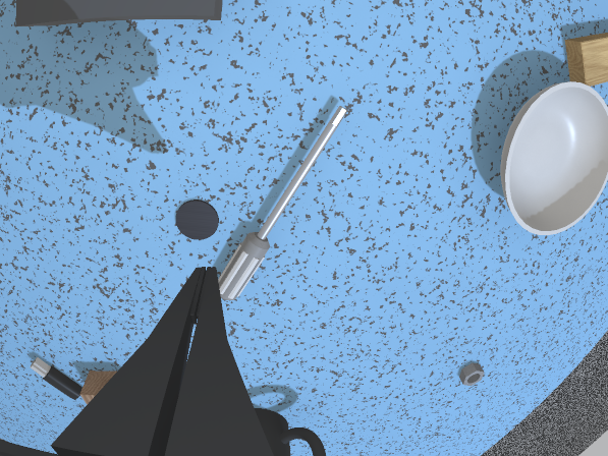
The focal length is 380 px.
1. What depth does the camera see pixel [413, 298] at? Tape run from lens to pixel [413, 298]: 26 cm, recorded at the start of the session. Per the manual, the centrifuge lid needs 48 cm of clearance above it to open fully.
26 cm
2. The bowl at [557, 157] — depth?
21.6 cm
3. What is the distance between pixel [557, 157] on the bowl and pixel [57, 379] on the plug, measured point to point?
42 cm
